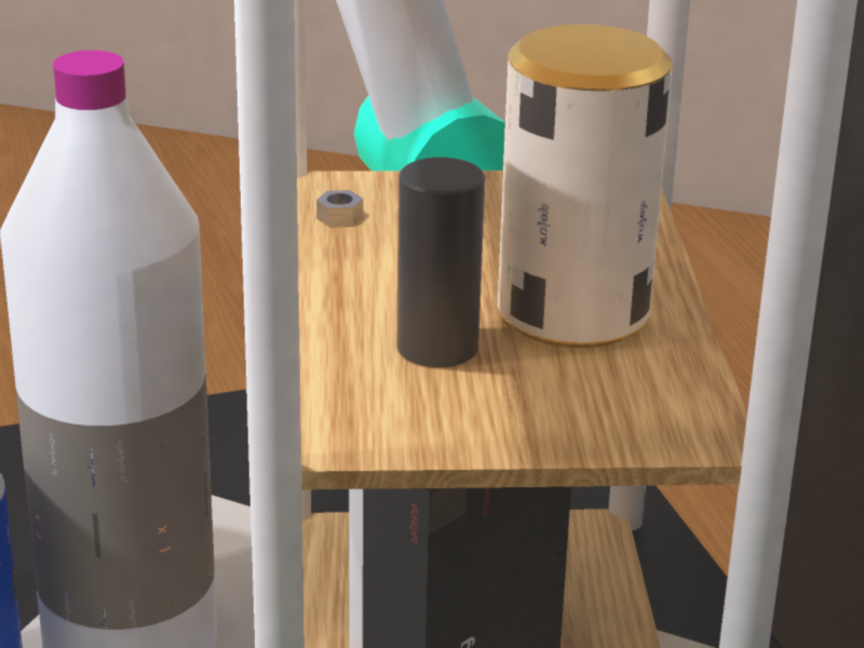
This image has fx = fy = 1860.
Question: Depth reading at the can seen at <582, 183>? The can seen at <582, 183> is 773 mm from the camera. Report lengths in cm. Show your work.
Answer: Distance = 77.3 cm (as stated)
So the depth is 77.3 cm.
